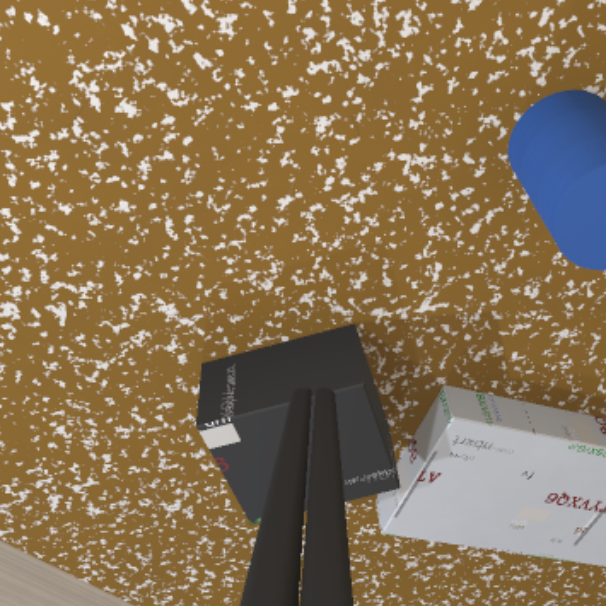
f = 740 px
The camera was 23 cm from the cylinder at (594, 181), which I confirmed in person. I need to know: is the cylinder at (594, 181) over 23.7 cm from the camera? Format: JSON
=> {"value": false}
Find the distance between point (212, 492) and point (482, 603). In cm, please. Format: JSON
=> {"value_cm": 20.5}
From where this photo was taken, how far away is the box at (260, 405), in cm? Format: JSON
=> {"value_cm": 31.3}
